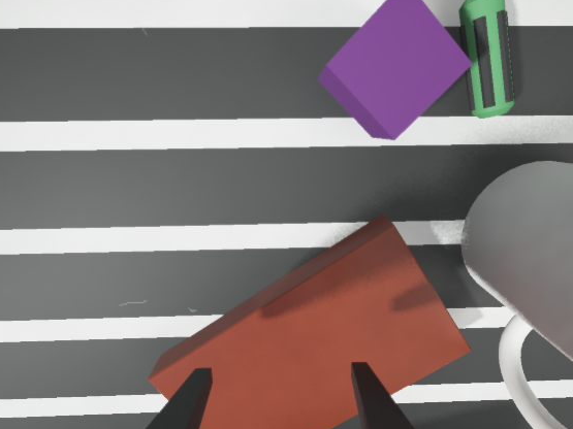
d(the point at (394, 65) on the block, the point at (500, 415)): 24 centimeters.
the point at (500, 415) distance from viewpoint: 22 centimeters.
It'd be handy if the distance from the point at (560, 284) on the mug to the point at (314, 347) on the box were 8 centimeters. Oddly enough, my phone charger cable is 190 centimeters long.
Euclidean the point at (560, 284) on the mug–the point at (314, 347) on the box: 12 centimeters.
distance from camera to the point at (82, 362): 21 centimeters.
